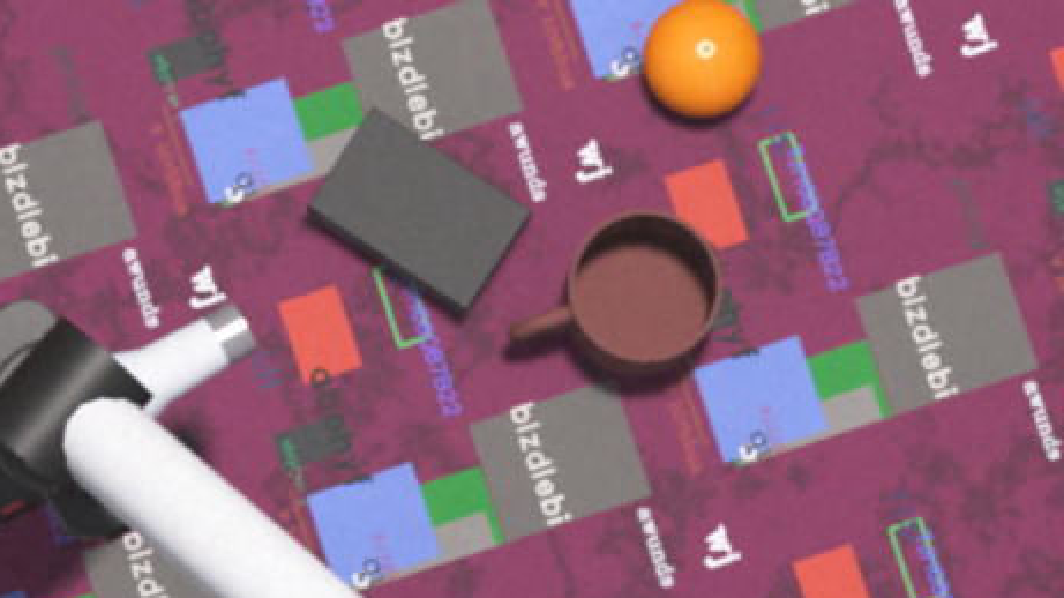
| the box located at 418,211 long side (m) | 0.11 |
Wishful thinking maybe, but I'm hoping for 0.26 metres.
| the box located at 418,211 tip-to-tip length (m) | 0.11 |
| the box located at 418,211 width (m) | 0.07 |
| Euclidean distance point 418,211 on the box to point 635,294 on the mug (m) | 0.14 |
